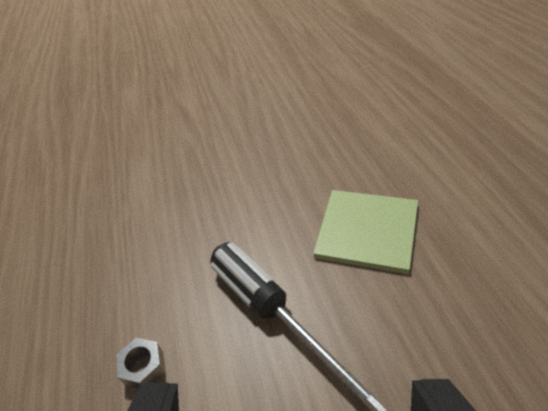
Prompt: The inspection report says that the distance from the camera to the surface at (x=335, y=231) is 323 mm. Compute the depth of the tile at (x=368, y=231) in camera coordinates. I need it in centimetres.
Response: 32 cm

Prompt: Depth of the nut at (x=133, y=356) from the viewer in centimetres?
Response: 27.2 cm

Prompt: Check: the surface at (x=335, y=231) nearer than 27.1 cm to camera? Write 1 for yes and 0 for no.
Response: 0

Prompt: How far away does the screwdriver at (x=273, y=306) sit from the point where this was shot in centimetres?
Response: 27.3 cm

